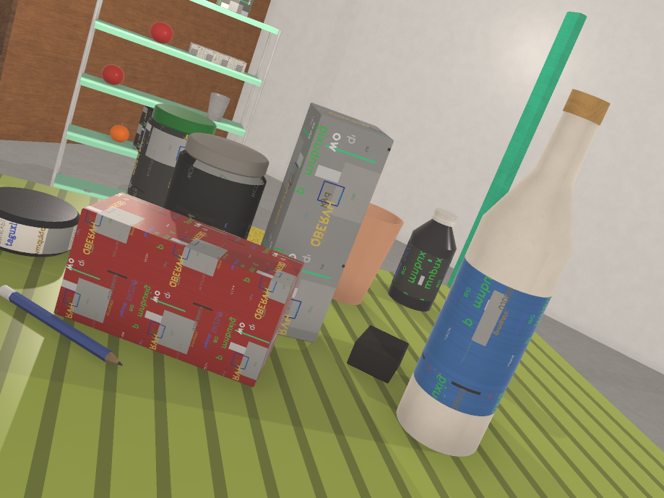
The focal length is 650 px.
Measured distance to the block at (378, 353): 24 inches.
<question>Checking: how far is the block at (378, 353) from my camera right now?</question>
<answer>24 inches.</answer>
